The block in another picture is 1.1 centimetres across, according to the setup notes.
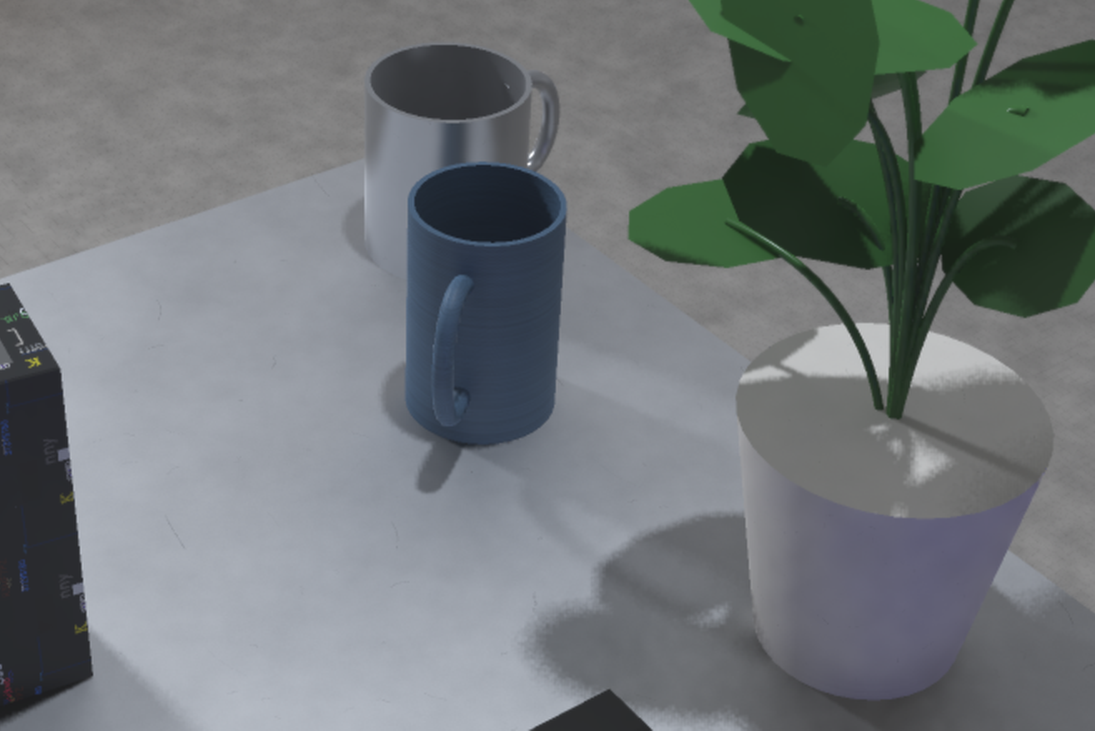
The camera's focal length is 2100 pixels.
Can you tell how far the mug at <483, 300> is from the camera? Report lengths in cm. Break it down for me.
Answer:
True size ≈ 7.2 cm
Endpoints: (407, 301), (560, 304)
Apparent size = √((560 − 407)² + (304 − 301)²) = 153 px
Distance = focal length × true size / apparent size = 2100 × 7.2 / 153 = 98.8 cm
